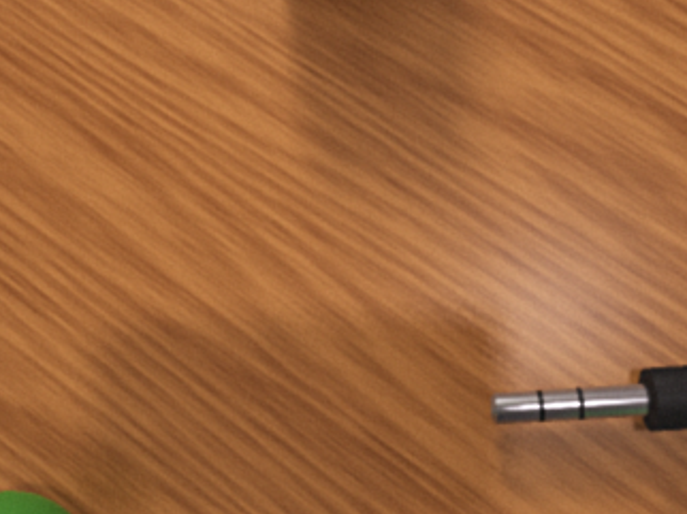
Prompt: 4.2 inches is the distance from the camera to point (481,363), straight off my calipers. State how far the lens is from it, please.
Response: 4.2 inches

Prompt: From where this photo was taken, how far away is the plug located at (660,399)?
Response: 3.6 inches

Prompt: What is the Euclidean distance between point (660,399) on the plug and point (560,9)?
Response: 2.6 inches

